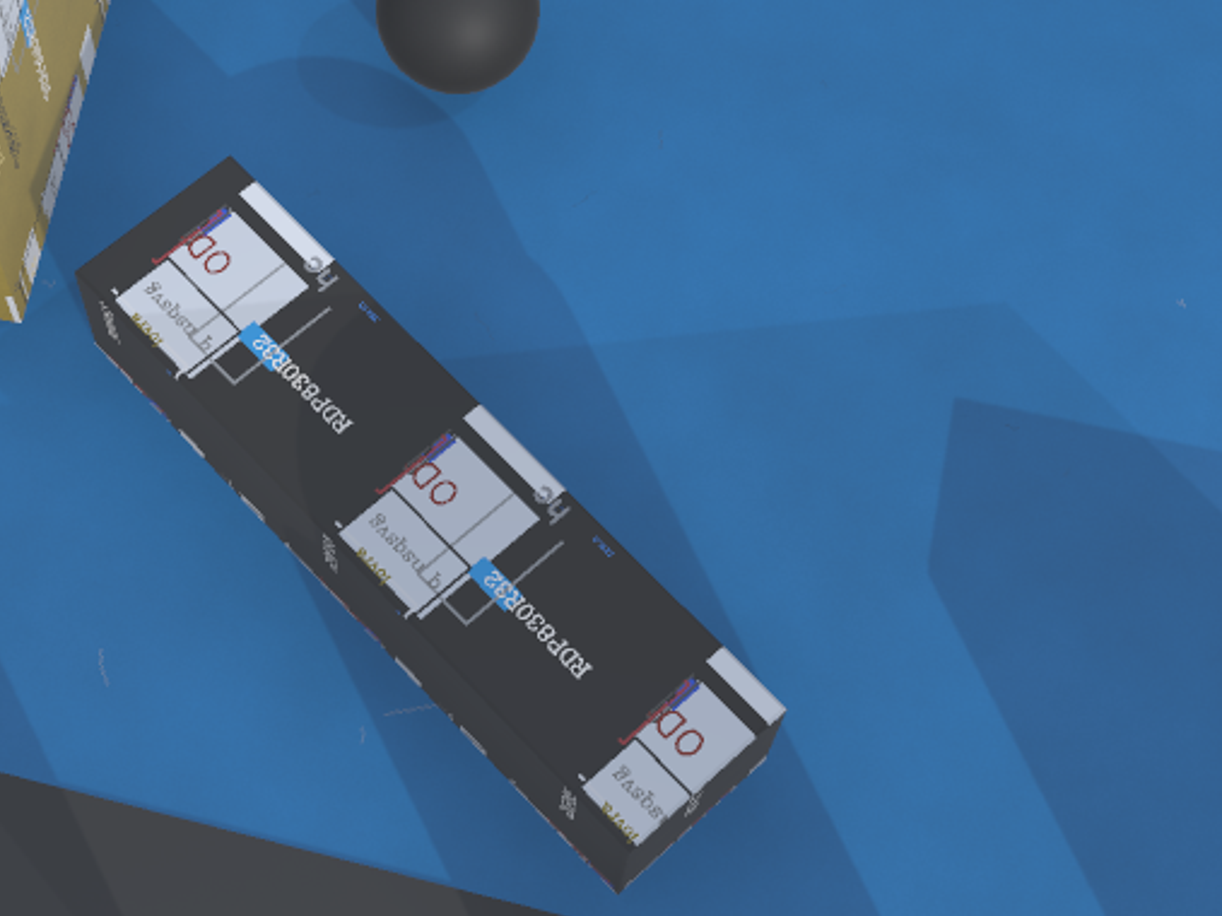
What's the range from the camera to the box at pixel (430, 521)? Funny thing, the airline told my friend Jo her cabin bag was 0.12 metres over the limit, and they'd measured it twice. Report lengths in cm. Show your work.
True size: about 5.3 cm
Edges: (336, 595), (507, 432)
Size in the image = sqrt((507 - 336)^2 + (595 - 432)^2) = 236 px
Focal length: about 2340 px
Depth = focal length * true size / size in the image = 2340 * 5.3 / 236 = 52.6 cm
